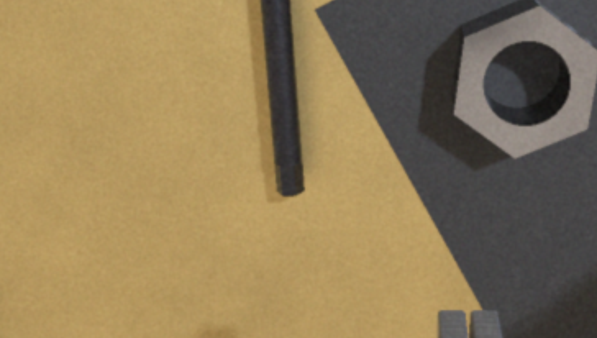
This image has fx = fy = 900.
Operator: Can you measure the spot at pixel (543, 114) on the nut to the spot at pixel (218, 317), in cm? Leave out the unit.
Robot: 13
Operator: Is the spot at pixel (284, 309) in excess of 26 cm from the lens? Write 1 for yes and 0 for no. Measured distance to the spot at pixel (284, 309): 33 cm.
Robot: 1
